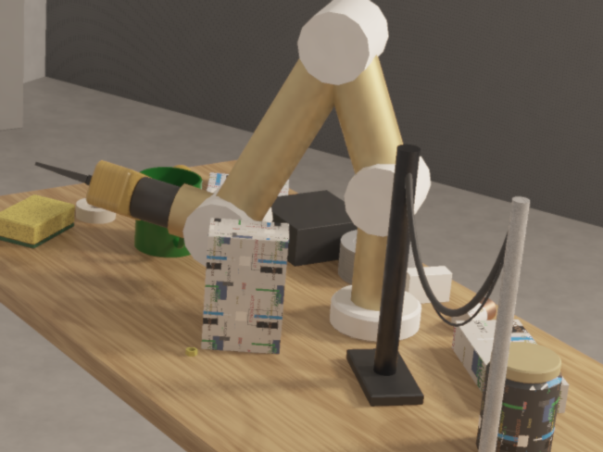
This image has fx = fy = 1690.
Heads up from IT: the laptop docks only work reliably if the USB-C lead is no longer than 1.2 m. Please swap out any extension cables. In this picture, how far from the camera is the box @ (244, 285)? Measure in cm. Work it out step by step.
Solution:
Real size ≈ 9.6 cm
Edges: (204, 283), (284, 288)
Size in pixels = √((284 - 204)² + (288 - 283)²) = 80 px
Distance from the camera = focal length × real size / size in pixels = 1690 × 9.6 / 80 = 202.8 cm
